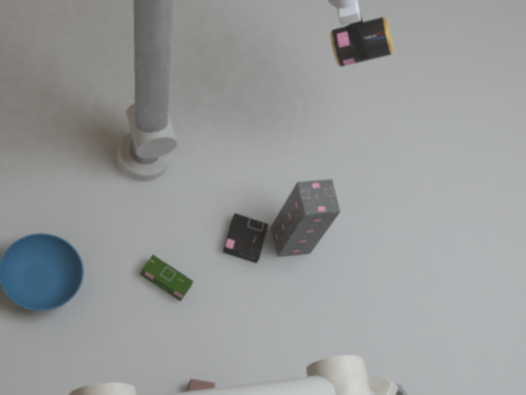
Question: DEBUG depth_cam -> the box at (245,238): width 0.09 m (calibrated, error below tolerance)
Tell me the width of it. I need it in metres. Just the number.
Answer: 0.09

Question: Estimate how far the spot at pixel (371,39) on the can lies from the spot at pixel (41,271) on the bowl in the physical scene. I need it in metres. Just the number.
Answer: 0.91

